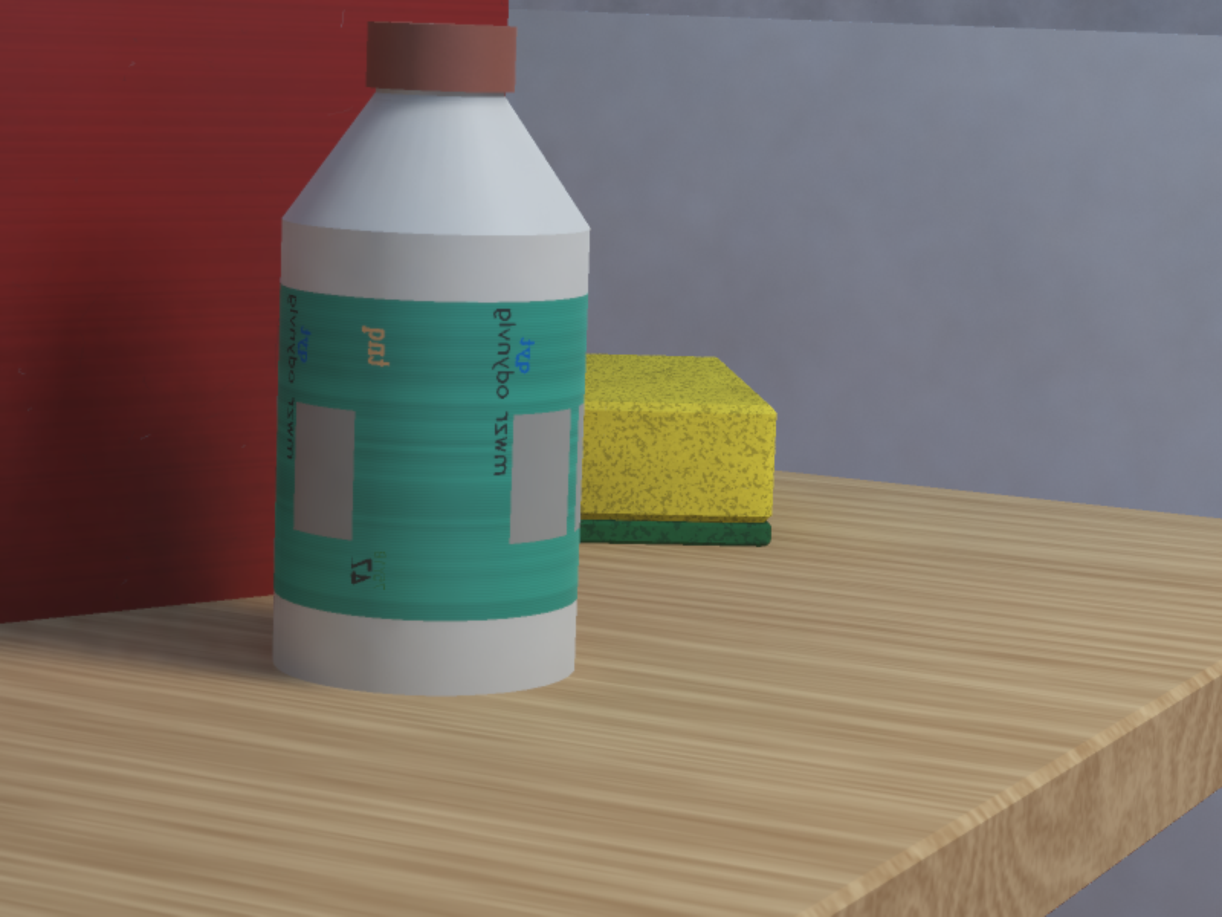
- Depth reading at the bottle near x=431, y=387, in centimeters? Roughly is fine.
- 60 cm
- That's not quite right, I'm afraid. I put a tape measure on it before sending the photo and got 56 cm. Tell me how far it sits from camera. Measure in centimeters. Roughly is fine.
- 56 cm
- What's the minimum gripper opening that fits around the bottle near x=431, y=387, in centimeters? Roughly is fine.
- 6 cm
